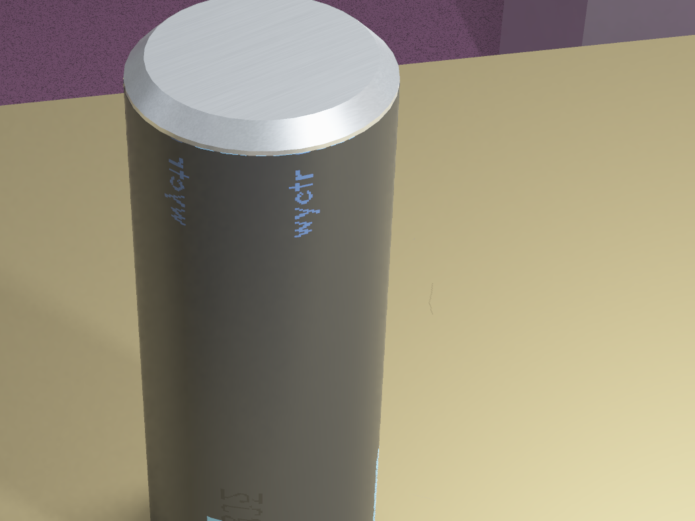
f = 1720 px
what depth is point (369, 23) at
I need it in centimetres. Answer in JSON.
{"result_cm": 225.1}
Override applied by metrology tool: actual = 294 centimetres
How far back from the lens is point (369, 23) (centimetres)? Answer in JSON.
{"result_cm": 294}
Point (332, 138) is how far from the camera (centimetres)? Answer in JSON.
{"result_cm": 41}
